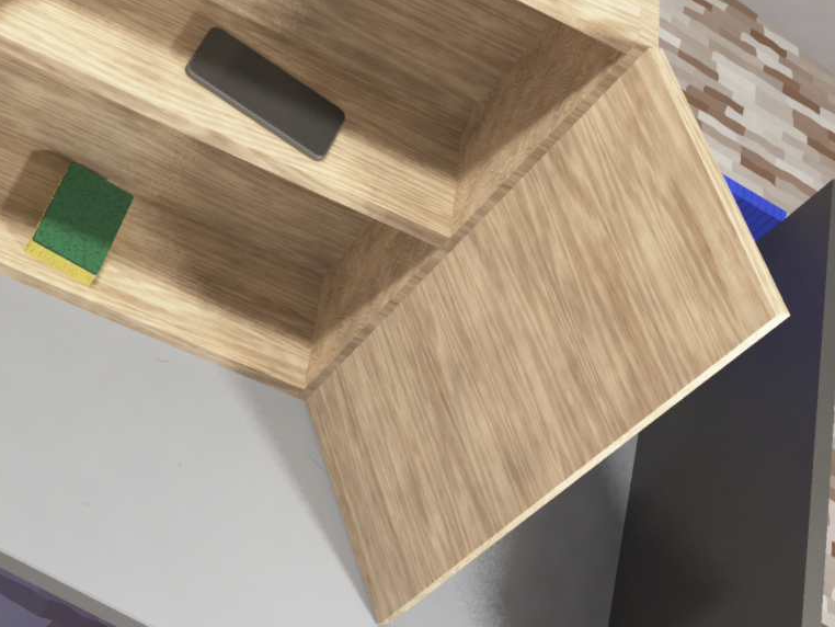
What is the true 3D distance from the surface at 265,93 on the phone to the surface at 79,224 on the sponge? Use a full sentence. From the surface at 265,93 on the phone to the surface at 79,224 on the sponge it is 0.29 m.
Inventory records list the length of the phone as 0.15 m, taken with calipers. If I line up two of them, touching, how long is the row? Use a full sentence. It works out to 0.3 m.
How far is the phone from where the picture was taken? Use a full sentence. The distance from the camera to the phone is 1.61 m.
